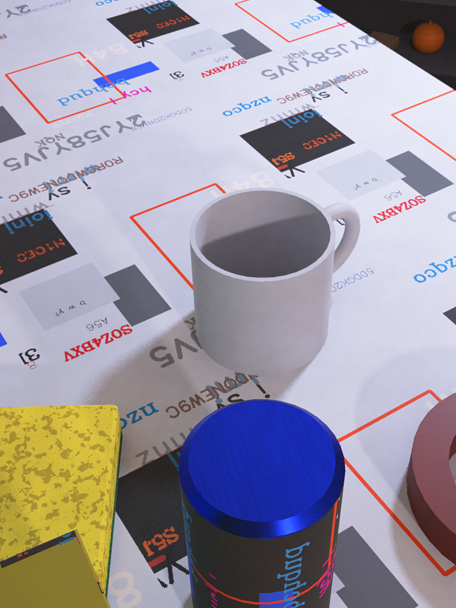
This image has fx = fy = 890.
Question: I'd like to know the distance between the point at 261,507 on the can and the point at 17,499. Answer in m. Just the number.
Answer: 0.168

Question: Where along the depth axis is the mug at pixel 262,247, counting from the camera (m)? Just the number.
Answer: 0.577

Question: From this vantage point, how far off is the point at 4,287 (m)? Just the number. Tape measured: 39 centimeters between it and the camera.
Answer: 0.39

